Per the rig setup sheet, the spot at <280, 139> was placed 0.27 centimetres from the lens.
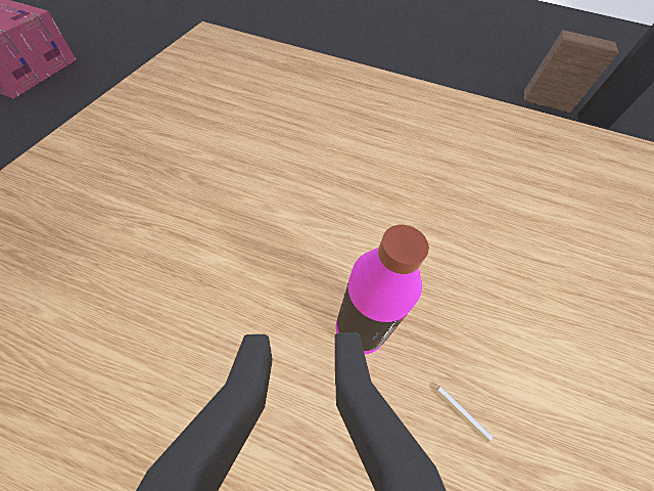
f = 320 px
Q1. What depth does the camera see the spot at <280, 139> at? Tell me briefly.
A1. About 49.5 centimetres, going by the photo. Is 0.27 centimetres a typo?

